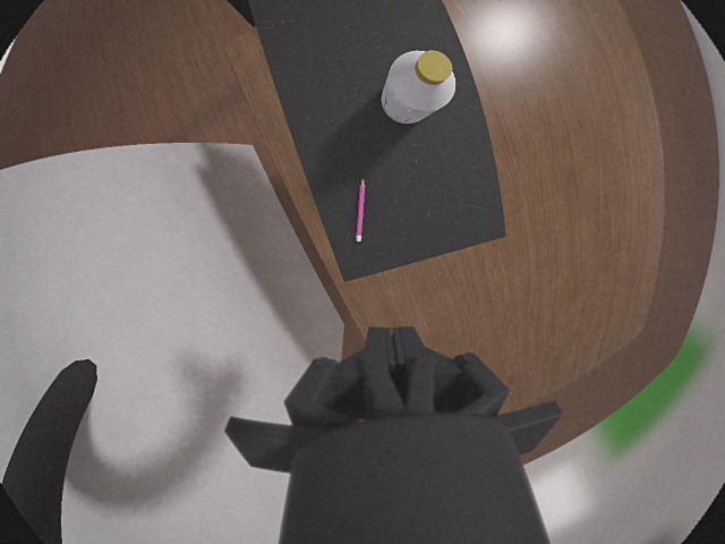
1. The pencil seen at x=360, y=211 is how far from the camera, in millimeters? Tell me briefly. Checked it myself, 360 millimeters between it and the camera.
The distance from the camera to the pencil seen at x=360, y=211 is 360 millimeters.
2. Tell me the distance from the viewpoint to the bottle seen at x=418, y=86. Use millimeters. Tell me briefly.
The distance between the lens and the bottle seen at x=418, y=86 is 190 millimeters.
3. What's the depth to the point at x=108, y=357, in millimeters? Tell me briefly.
The point at x=108, y=357 has a depth from the camera of 234 millimeters.
